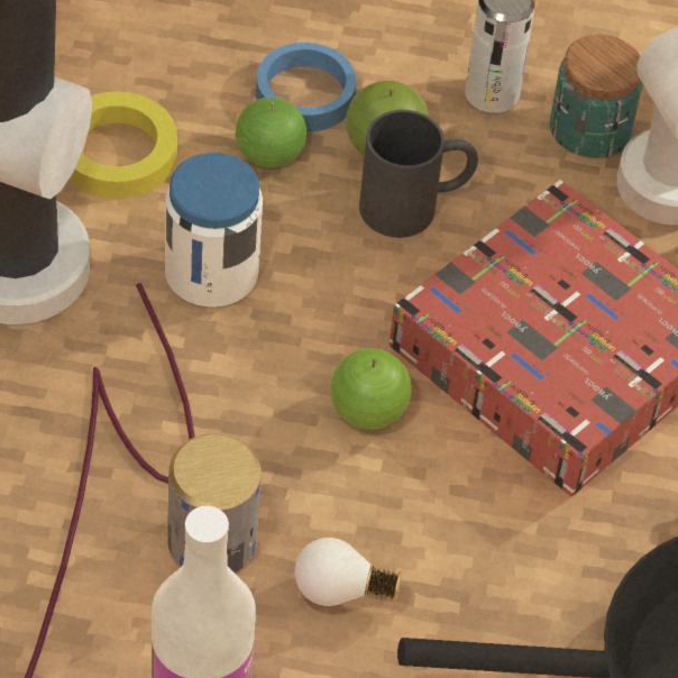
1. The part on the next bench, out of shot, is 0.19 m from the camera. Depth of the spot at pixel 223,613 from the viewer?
Approx. 1.8 m
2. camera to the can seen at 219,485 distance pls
Approx. 1.99 m
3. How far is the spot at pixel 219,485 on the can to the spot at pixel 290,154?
Approx. 0.43 m
